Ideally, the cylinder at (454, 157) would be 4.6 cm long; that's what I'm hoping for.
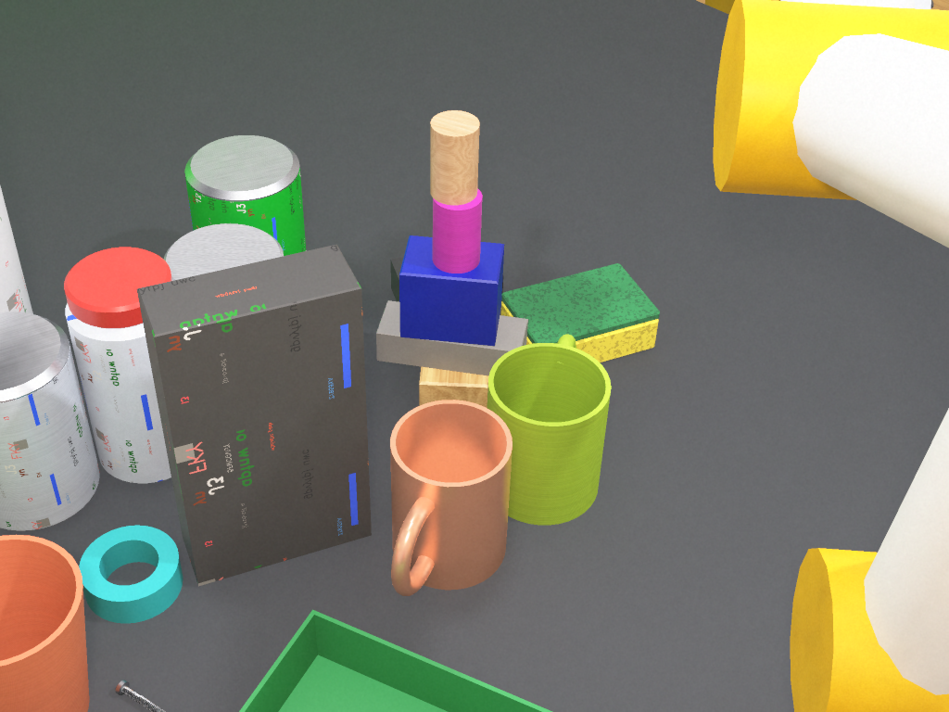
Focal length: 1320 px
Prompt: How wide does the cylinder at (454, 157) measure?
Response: 2.7 cm

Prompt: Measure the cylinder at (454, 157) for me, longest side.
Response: 5.3 cm

